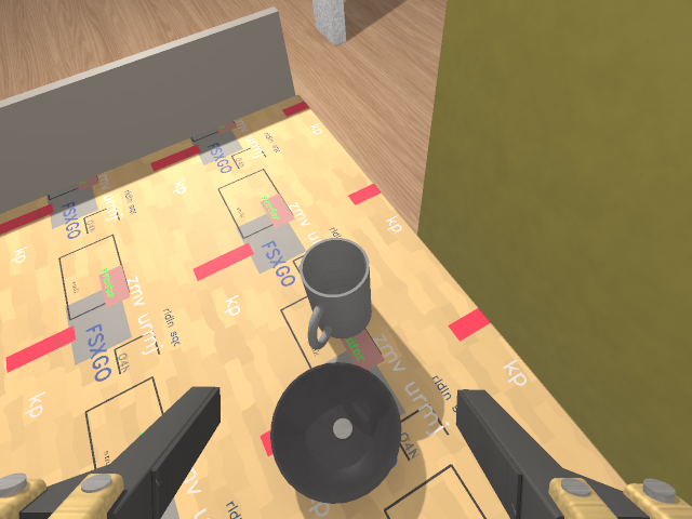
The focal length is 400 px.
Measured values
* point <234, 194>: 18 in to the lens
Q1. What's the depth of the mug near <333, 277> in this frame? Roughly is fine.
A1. about 14 in

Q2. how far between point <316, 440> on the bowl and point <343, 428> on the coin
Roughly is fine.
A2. about 1 in

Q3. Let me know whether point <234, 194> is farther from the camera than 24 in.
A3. no

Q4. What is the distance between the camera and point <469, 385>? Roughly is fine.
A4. about 13 in

